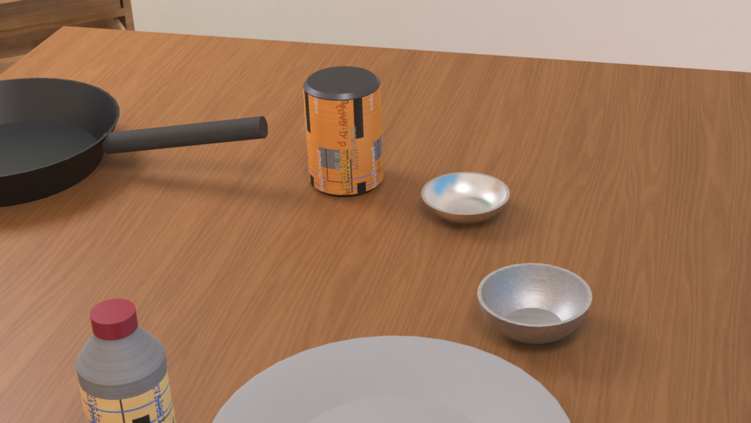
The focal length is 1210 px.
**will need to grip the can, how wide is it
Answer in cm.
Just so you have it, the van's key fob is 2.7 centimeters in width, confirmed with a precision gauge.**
7.2

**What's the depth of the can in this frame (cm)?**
114.2

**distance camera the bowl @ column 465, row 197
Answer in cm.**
116.4

